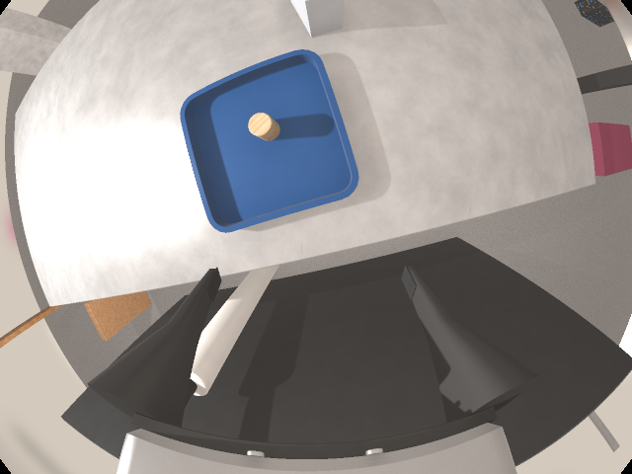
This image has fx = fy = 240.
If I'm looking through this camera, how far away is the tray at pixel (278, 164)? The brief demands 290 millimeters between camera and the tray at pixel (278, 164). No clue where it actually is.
295 millimeters.

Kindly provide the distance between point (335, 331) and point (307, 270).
558 millimeters.

